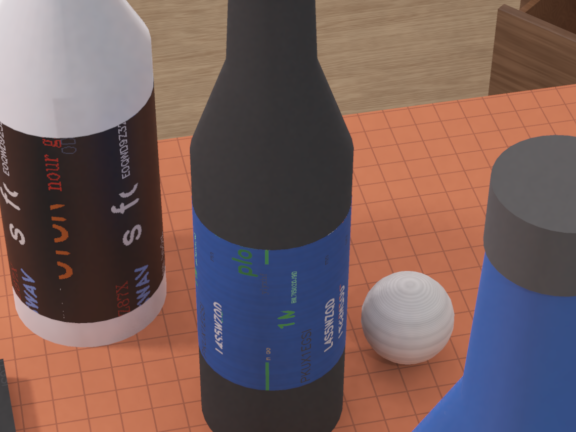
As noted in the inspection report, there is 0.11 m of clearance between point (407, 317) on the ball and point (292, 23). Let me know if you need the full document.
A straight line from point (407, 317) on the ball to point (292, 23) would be 0.11 m long.
